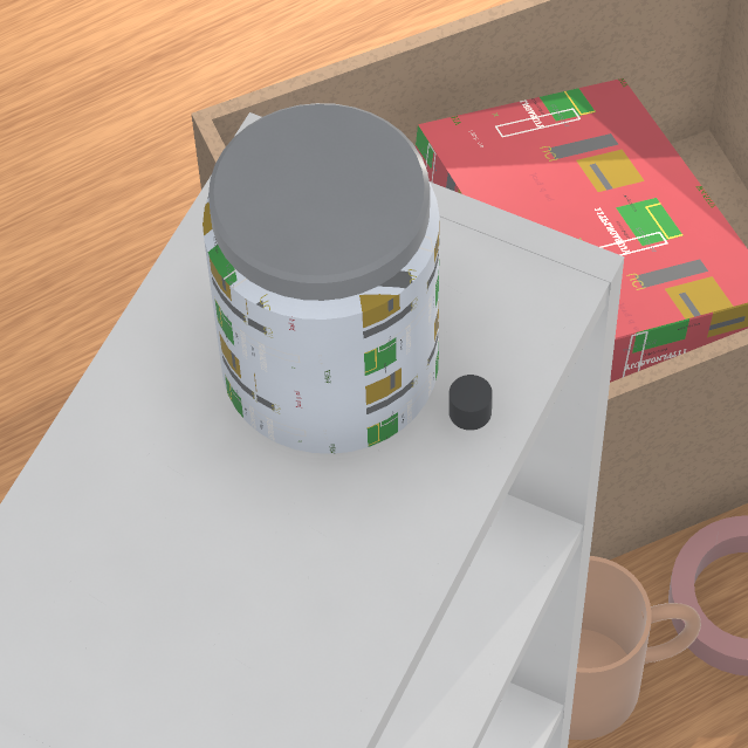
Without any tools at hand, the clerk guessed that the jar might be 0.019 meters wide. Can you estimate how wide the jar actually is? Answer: 0.084 meters
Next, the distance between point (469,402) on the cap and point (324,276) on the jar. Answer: 0.12 meters
